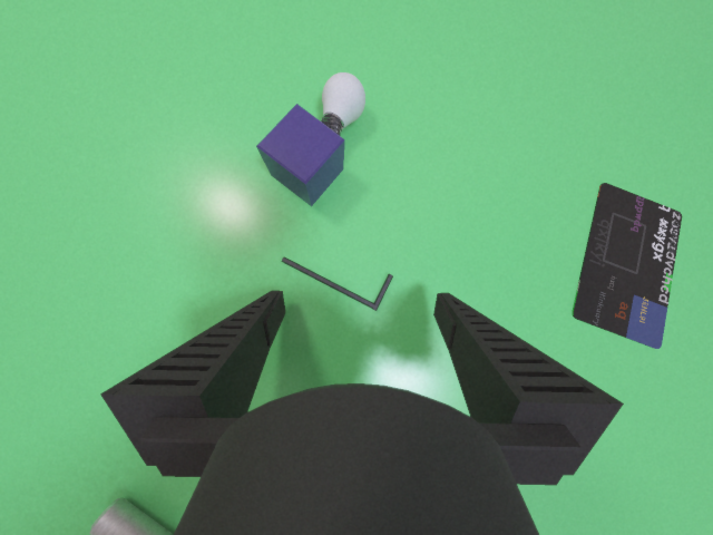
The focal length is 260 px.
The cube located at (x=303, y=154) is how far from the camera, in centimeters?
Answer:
11.4 cm
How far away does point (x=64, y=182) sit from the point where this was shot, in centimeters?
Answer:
13.1 cm
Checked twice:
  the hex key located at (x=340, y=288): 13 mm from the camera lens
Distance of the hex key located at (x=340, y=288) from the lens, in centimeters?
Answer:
It looks closer to 13.2 cm, so I'd double-check that 13 mm.
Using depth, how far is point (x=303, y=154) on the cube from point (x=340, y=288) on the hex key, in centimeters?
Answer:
6.5 cm
